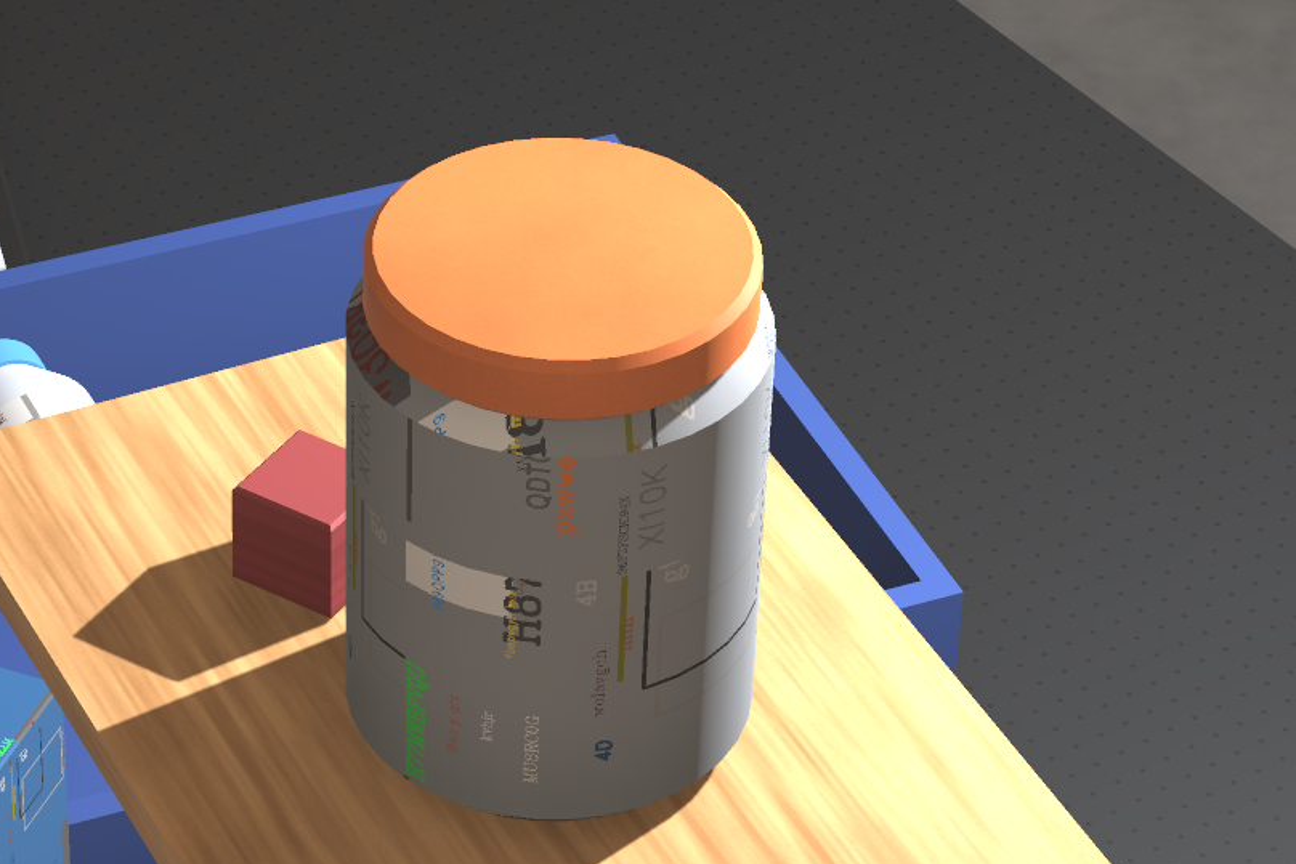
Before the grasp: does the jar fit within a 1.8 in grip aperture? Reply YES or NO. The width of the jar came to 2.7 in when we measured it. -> NO
